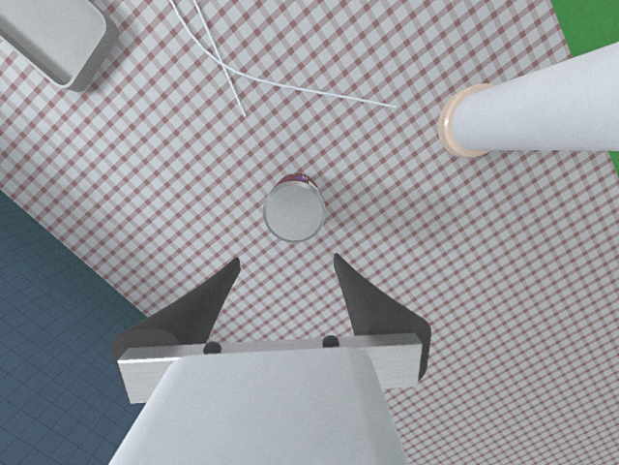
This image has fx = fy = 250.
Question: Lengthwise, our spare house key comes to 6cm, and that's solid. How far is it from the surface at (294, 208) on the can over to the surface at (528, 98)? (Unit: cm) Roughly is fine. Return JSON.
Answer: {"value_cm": 23}

